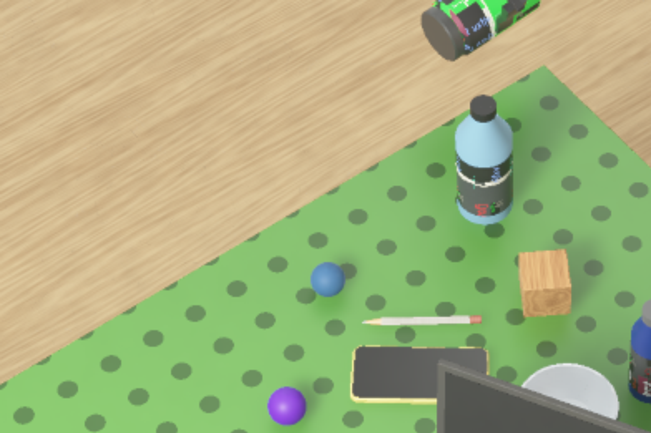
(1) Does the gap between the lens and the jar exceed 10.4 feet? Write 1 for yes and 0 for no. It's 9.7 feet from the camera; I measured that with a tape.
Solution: 0
